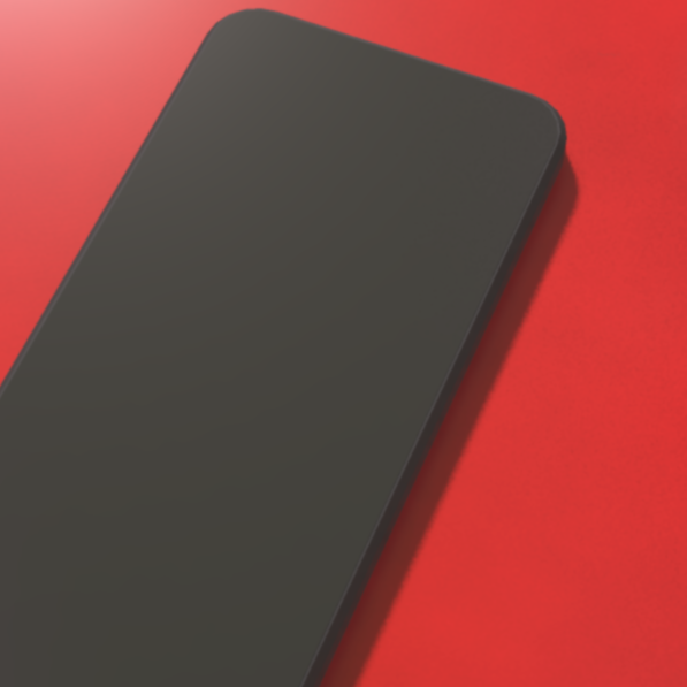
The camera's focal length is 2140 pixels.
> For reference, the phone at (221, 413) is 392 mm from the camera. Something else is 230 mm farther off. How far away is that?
622 mm
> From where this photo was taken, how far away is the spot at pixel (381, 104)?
About 428 mm
